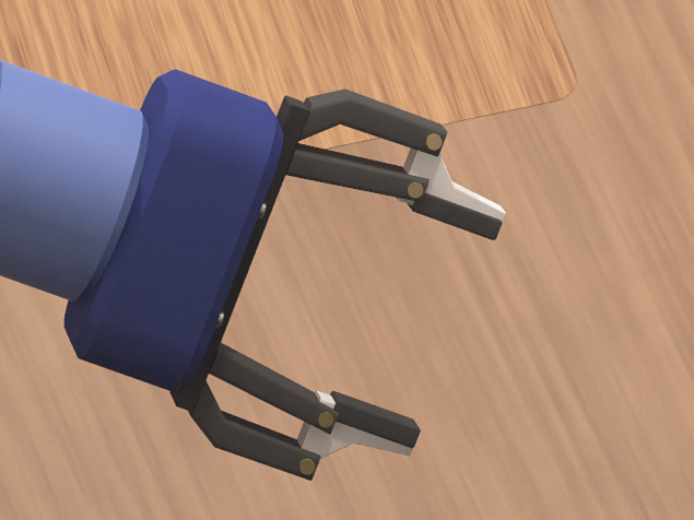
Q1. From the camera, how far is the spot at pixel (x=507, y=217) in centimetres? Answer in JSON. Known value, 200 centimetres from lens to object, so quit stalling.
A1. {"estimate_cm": 200}

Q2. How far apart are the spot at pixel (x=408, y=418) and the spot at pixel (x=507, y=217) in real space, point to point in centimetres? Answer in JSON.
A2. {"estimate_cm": 22}

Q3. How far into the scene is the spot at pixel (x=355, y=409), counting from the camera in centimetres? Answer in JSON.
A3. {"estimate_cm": 178}

